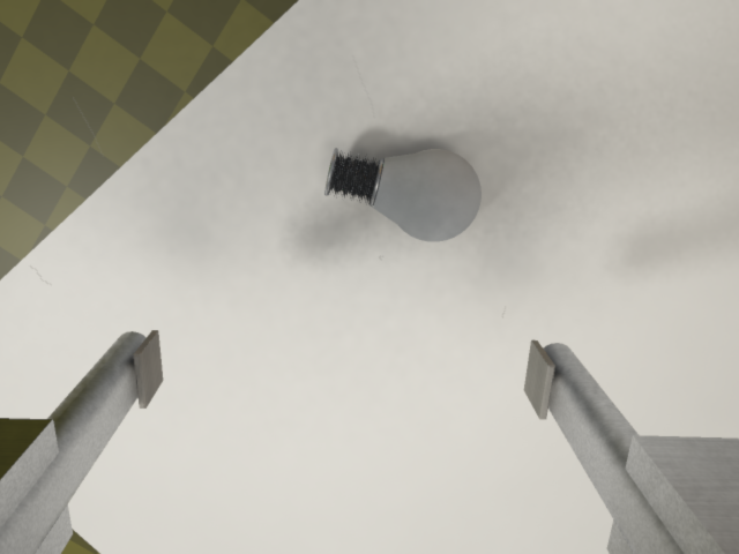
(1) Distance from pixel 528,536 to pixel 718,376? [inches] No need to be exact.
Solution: 4 inches
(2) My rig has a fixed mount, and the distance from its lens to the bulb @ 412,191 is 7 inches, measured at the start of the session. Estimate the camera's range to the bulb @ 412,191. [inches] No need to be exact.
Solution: 7 inches
